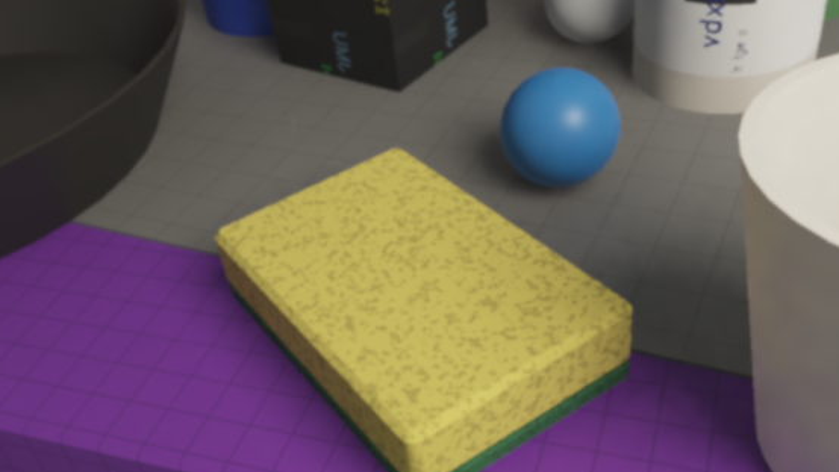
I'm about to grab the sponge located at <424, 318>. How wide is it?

About 72 millimetres across.

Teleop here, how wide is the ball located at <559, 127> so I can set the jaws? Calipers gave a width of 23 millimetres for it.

23 millimetres wide.

